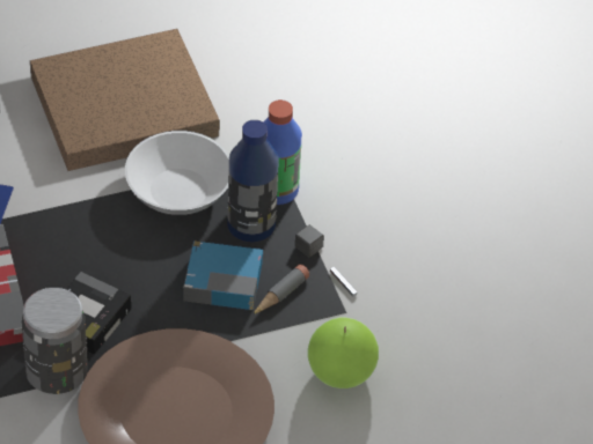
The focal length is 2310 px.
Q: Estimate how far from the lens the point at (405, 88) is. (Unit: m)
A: 3
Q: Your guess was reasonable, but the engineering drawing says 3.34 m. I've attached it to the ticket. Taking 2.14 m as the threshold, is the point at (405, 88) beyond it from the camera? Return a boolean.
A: True
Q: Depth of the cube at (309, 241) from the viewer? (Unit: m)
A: 3.1
